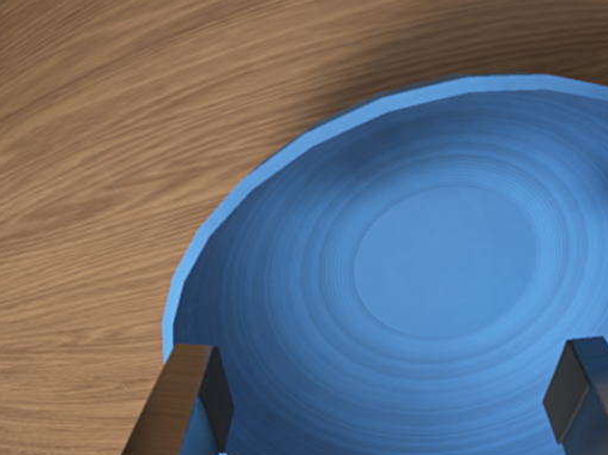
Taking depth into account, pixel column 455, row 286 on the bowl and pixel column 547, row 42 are 0.107 m apart.
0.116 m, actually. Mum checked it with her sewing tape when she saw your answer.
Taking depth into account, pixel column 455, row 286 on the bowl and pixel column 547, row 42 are 0.116 m apart.
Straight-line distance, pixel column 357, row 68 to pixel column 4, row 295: 0.246 m.
